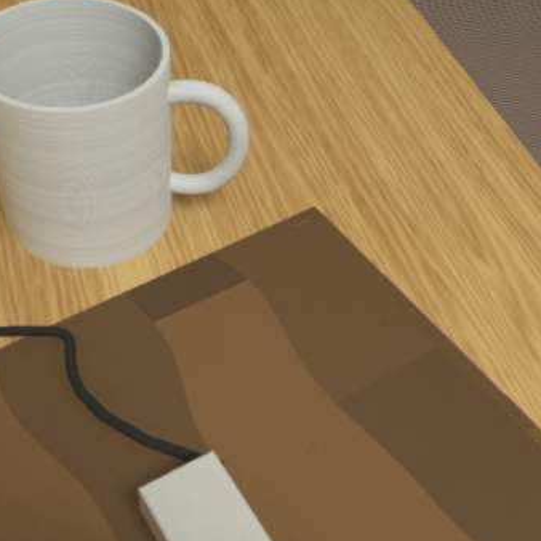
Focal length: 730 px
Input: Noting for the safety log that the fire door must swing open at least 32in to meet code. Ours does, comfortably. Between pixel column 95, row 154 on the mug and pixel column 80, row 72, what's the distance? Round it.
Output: 3in.
